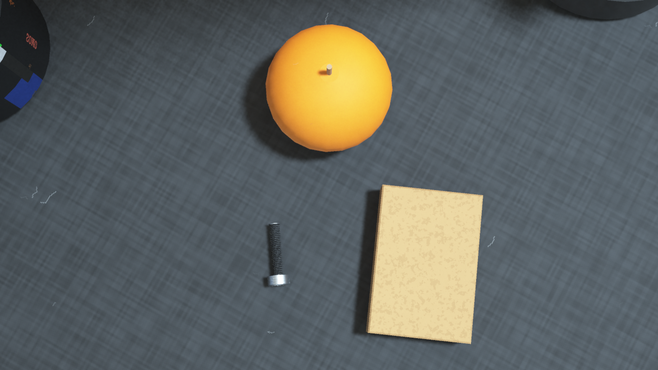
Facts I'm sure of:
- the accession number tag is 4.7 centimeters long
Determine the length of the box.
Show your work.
Depth ≈ 41.9 cm
Edge pixels: (418, 337), (433, 190)
Size in pixels = √((433 − 418)² + (337 − 190)²) = 148 px
Focal length ≈ 830 px
Actual size = depth × size in pixels / focal length = 41.9 × 148 / 830 = 7.5 cm
